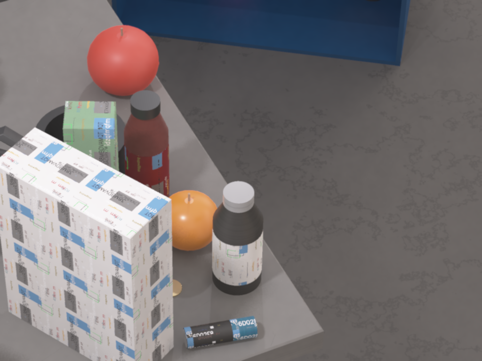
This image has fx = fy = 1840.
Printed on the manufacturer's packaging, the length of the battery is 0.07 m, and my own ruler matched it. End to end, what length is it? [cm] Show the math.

True span ≈ 7.0 cm, as given
No estimate is needed, so the answer is 7.0 cm.
